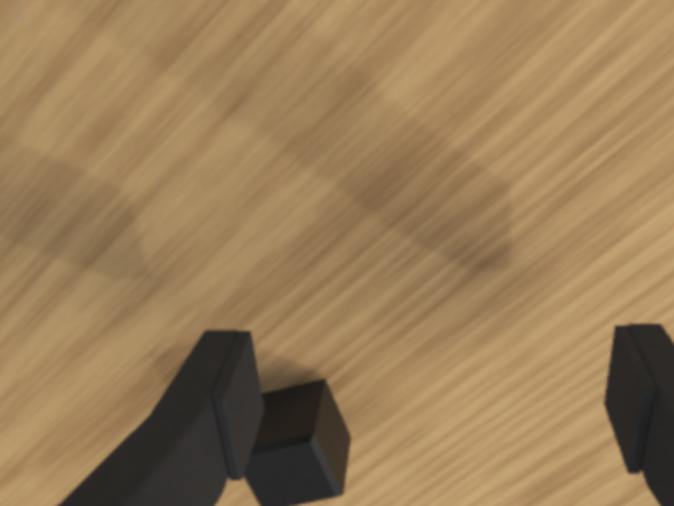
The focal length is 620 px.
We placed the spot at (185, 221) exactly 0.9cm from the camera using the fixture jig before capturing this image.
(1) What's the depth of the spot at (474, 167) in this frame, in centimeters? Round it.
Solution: 13cm
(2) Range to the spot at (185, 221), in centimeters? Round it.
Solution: 0.9cm can't be right. It looks like about 14cm.
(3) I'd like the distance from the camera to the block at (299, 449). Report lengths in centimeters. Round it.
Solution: 14cm
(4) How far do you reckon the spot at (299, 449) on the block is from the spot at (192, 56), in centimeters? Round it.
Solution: 9cm
